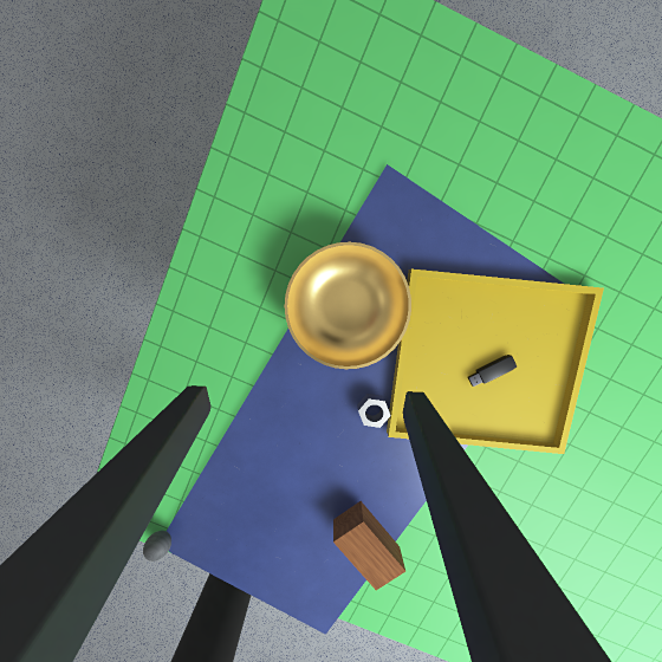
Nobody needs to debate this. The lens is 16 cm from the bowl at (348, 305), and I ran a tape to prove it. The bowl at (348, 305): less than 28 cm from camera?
yes

